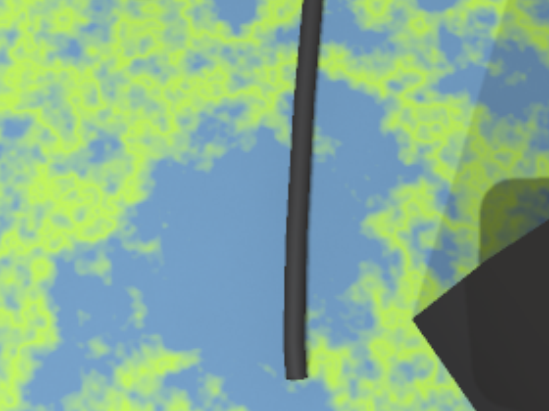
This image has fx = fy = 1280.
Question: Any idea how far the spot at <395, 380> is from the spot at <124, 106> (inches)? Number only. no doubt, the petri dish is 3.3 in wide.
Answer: 3

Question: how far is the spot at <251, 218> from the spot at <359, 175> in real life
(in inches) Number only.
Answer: 0.9

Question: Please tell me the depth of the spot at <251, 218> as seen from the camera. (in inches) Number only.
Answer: 9.9

